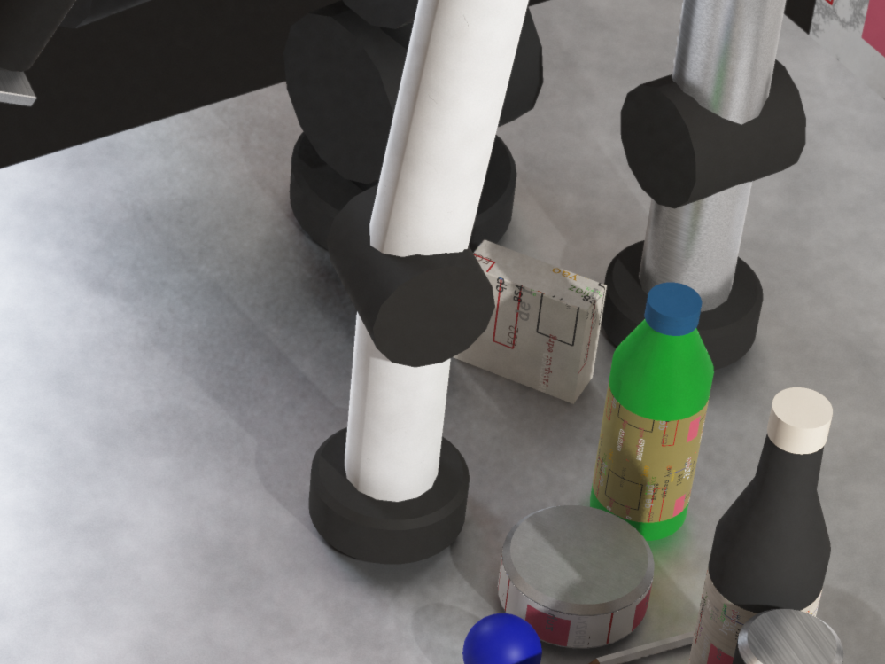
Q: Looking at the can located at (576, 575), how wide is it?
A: about 0.08 m
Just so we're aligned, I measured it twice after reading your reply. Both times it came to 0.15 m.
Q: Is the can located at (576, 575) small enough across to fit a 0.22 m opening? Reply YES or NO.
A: YES
